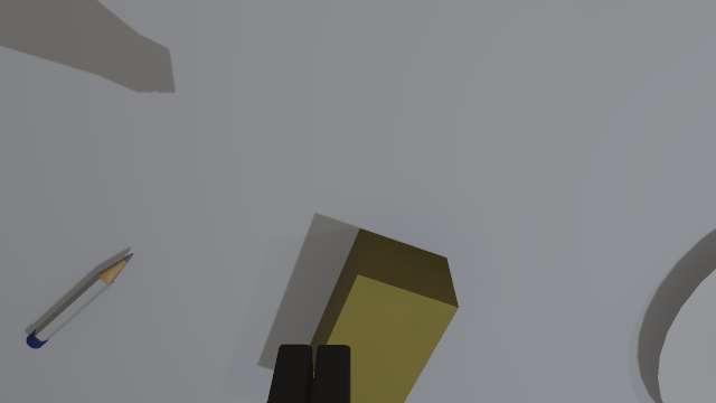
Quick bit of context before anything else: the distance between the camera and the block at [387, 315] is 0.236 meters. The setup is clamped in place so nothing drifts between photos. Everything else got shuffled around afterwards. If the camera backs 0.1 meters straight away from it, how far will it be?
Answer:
Going by the figure you gave, it's 0.336 meters.
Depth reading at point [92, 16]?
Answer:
It's 0.222 meters away.
